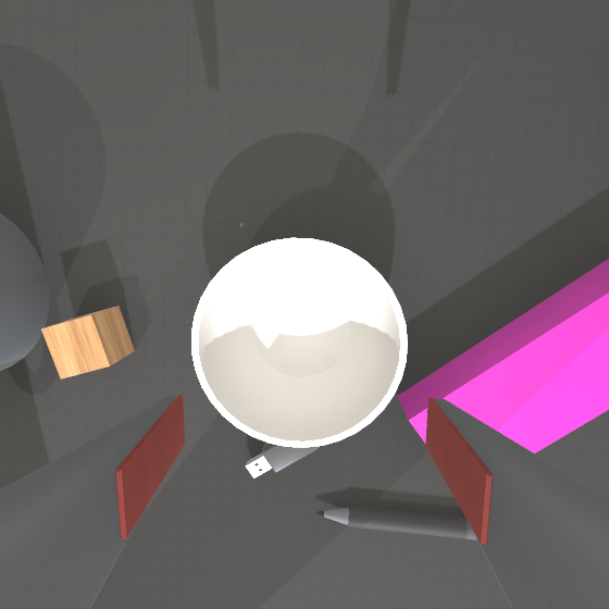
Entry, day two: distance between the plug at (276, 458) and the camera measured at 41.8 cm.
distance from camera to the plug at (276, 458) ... 41.8 cm
